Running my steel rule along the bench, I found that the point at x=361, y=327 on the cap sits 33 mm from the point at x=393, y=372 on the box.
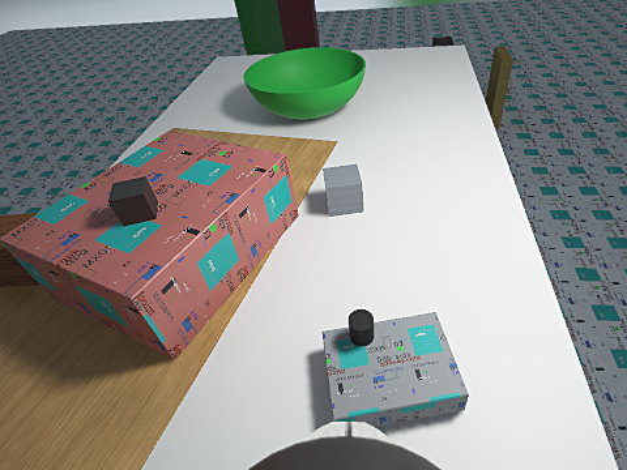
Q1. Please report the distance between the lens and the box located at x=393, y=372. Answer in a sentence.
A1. The distance from the camera to the box located at x=393, y=372 is 231 mm.

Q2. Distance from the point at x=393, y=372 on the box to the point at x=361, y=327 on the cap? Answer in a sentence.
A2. The 3D distance between the point at x=361, y=327 on the cap and the point at x=393, y=372 on the box comes to 33 mm.

